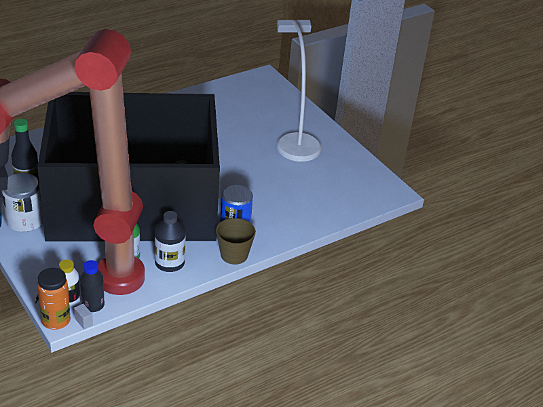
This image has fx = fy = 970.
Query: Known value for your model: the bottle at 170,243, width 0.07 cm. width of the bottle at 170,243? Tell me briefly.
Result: Roughly 0.07m. The 0.07 cm figure must have the wrong number or unit.
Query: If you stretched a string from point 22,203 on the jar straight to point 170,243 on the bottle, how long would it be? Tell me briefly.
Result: It comes to 0.36m.
